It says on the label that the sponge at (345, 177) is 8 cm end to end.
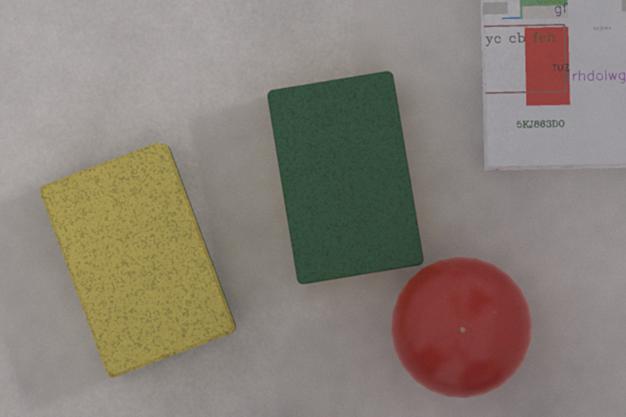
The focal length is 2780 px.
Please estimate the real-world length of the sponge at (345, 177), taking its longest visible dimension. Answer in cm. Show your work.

Real span ≈ 8.0 cm (as stated)
There's nothing to calculate: the length is 8.0 cm.
